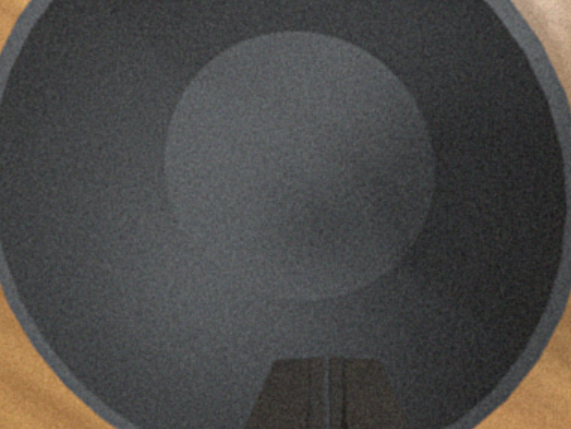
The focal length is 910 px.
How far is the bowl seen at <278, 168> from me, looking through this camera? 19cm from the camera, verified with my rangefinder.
19cm

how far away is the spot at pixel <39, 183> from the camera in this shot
17.9cm

